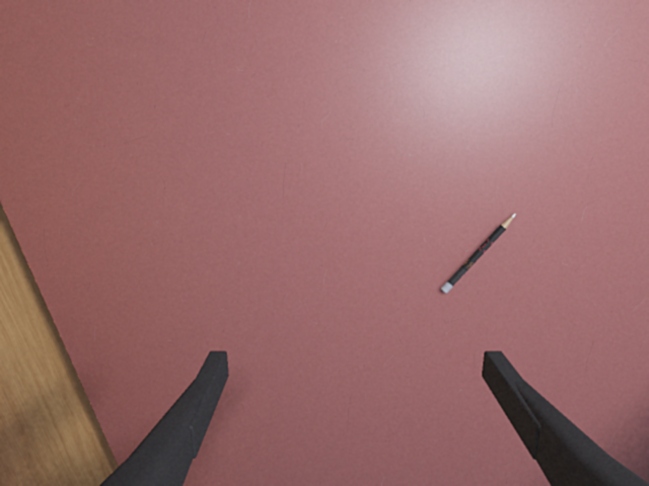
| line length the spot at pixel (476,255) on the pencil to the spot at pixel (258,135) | 24 cm |
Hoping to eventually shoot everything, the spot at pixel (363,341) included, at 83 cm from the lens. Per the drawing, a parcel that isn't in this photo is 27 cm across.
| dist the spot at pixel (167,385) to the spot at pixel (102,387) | 7 cm |
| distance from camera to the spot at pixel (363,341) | 43 cm |
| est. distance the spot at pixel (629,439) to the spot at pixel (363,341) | 31 cm |
